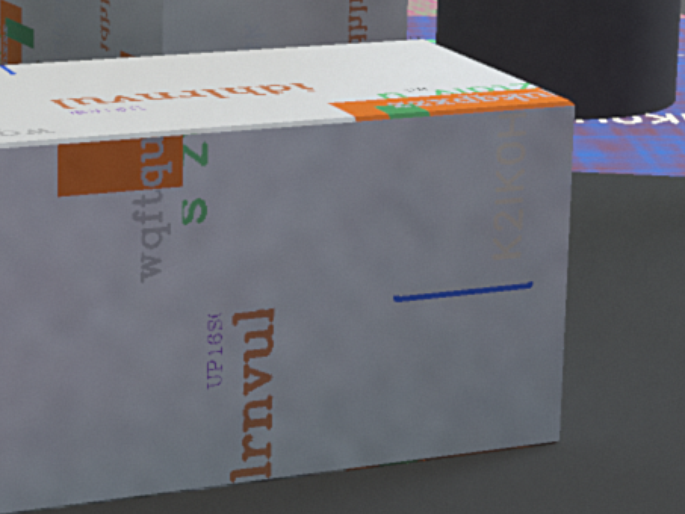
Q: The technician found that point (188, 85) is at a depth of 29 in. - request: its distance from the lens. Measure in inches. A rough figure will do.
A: 29 in
